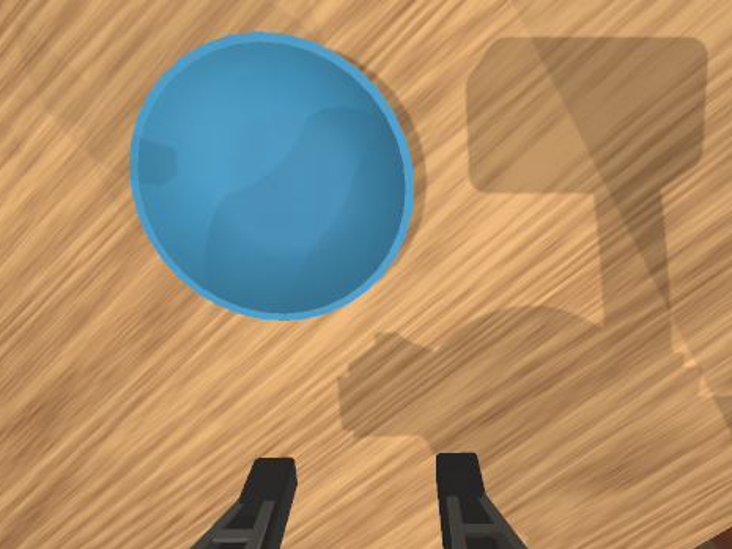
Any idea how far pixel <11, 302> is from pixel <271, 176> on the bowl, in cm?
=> 13.3cm
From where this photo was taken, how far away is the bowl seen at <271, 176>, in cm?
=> 21.4cm
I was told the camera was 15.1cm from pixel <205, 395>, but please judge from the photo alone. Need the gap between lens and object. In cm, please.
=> 25cm
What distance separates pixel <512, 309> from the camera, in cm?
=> 22.8cm
